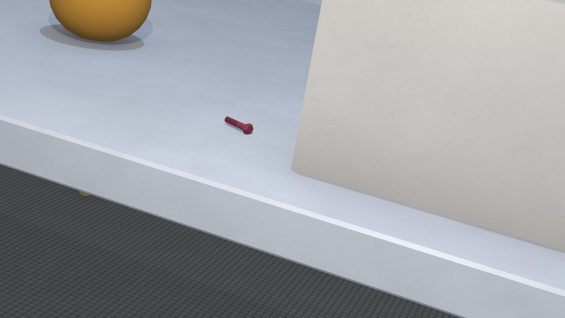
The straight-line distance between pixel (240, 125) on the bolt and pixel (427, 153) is 13 cm.
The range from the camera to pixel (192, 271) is 174 cm.
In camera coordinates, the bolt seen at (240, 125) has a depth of 51 cm.
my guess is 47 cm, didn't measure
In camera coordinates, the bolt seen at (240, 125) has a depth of 51 cm.
